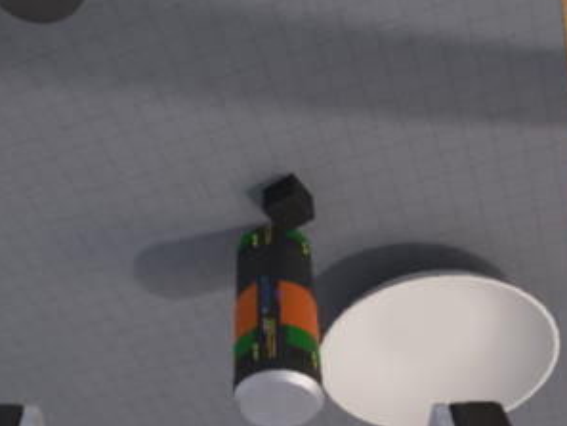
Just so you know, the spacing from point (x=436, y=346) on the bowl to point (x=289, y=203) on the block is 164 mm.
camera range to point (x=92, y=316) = 457 mm
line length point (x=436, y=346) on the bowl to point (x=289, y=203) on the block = 164 mm
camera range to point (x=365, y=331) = 466 mm
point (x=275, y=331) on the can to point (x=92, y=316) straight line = 161 mm
